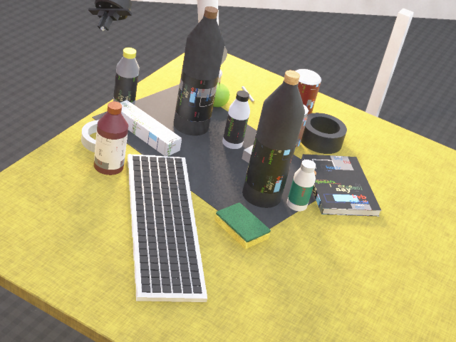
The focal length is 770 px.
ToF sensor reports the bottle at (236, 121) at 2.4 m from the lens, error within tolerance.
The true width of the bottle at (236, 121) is 0.06 m.
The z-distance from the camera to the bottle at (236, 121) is 2.4 m.
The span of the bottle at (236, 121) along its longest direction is 0.2 m.
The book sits 2.36 m from the camera.
